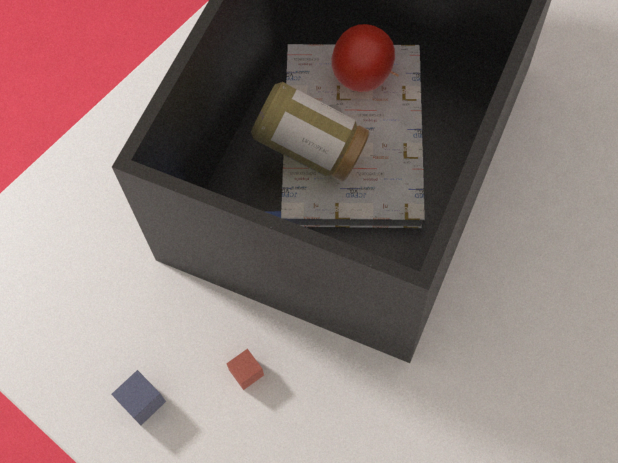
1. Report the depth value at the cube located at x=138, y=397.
~93 cm
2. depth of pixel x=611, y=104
~109.3 cm
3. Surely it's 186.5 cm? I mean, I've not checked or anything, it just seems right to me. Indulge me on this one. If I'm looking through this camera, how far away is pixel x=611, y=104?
~109.3 cm
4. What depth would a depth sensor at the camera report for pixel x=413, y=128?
~105.6 cm
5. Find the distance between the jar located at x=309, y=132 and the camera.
~97.1 cm
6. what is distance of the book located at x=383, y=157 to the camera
~104.3 cm
